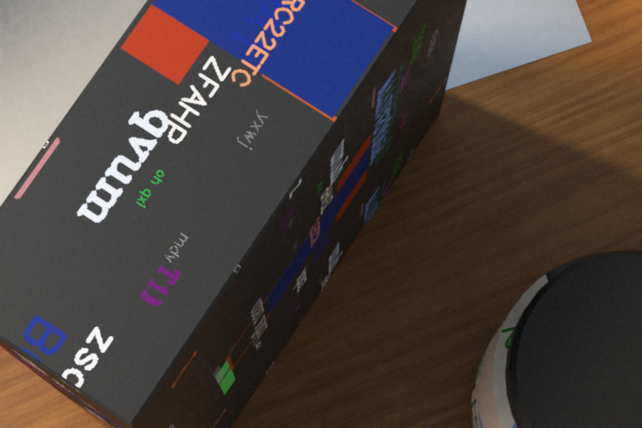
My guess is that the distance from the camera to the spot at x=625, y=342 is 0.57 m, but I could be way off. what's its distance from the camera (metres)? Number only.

0.524

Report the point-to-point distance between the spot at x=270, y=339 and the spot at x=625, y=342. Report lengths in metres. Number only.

0.12

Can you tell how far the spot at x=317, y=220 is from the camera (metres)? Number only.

0.504

